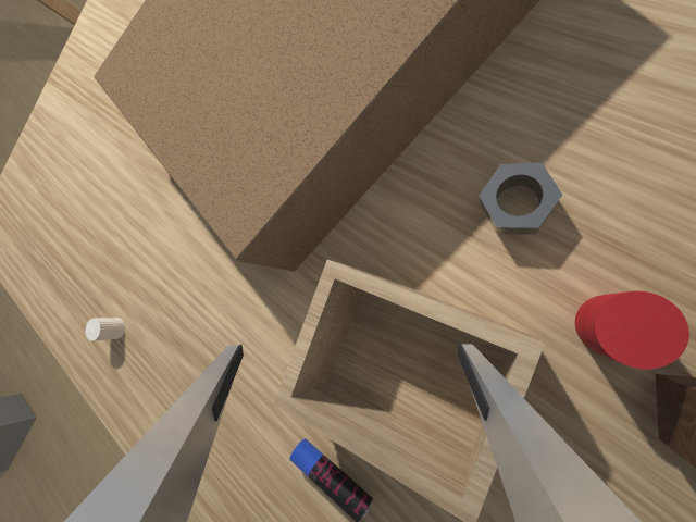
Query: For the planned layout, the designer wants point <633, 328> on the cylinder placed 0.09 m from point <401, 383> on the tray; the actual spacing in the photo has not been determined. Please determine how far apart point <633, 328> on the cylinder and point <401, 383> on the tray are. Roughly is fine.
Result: A straight line from point <633, 328> on the cylinder to point <401, 383> on the tray would be 0.11 m long.
